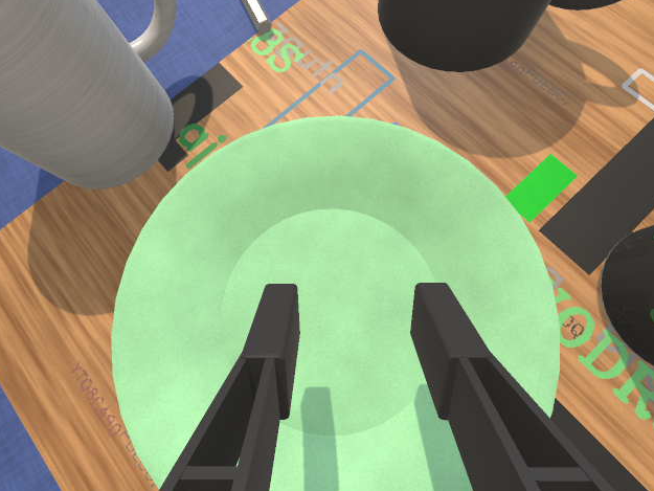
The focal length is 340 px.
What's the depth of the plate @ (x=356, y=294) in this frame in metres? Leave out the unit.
0.156
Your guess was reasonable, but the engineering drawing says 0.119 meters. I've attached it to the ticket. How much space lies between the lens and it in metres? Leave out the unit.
0.119
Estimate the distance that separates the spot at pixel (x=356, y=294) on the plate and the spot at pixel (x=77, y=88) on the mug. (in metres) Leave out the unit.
0.106
